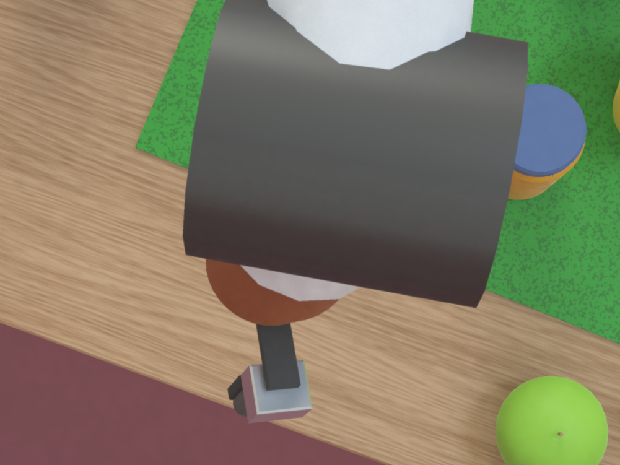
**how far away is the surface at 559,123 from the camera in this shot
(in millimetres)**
1007

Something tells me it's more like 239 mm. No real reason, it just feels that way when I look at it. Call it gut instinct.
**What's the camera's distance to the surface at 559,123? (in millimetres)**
1007

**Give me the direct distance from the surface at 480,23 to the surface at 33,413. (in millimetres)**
1114

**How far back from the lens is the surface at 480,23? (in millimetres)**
1145

